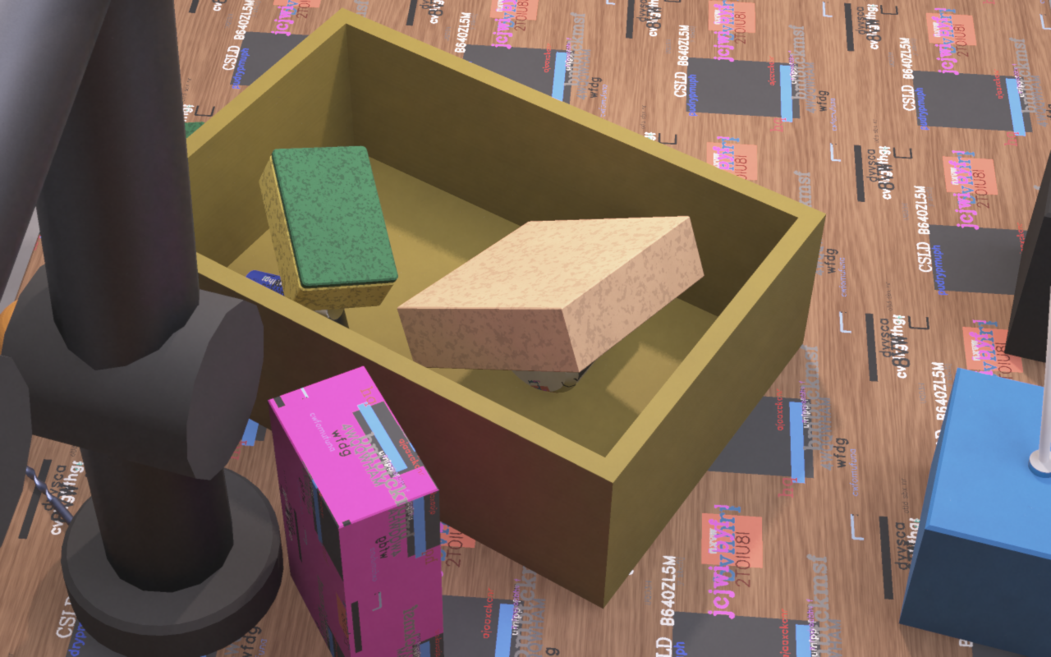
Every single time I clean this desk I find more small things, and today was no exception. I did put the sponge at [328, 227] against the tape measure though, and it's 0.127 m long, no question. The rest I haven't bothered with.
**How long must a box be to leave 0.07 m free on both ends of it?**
0.267 m

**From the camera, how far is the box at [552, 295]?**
Roughly 1.307 m

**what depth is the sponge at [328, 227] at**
Roughly 1.427 m

